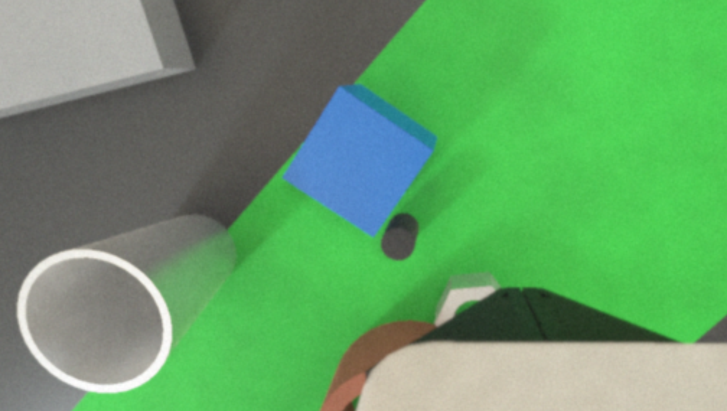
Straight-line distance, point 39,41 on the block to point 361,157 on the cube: 6.6 inches.
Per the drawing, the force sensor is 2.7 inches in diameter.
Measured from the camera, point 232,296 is 12.6 inches away.
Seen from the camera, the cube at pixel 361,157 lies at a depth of 9.1 inches.
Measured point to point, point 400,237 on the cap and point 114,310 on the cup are 5.8 inches apart.
